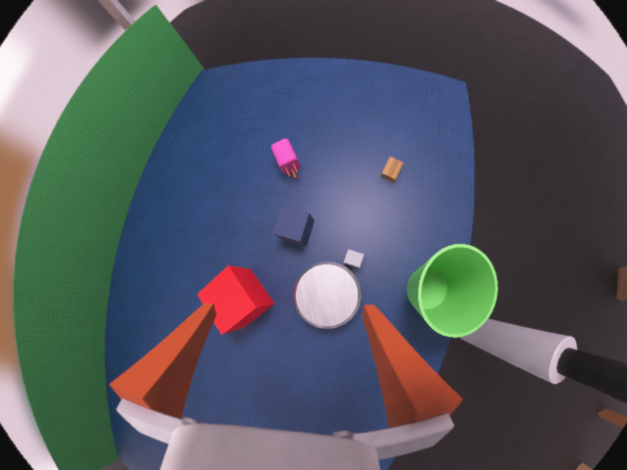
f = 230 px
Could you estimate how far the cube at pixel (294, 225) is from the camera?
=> The depth is 293 mm.
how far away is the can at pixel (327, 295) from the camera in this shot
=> About 270 mm.
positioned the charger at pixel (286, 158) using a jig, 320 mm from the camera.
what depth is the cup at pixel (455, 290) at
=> That's 247 mm.
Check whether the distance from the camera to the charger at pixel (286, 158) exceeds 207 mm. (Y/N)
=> Y
